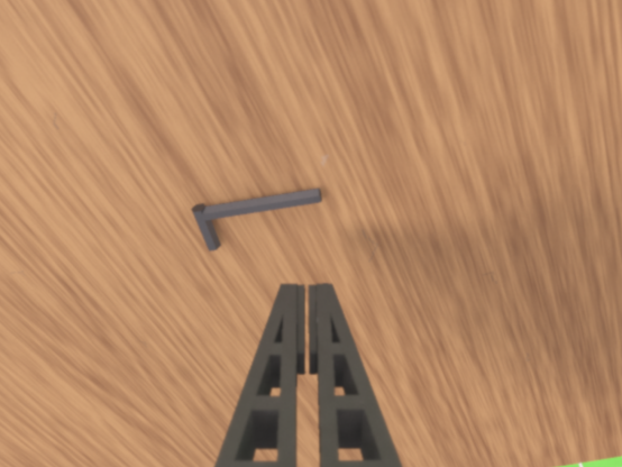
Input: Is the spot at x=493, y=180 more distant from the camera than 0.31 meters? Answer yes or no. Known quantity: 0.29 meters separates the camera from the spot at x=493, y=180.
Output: No.
